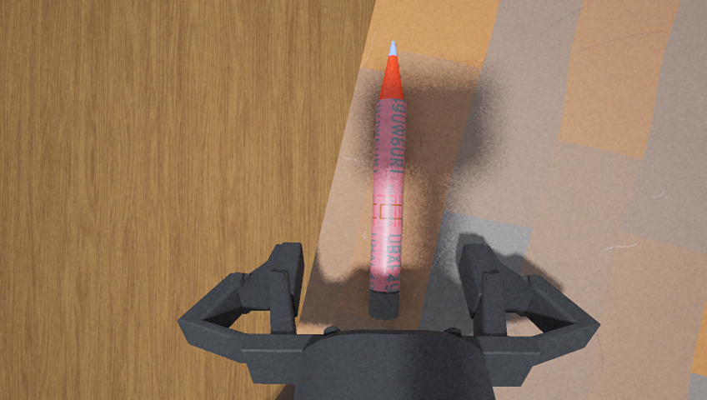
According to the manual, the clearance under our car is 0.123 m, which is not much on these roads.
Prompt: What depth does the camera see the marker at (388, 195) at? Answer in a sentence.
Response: The camera sees the marker at (388, 195) at a depth of 0.17 m.

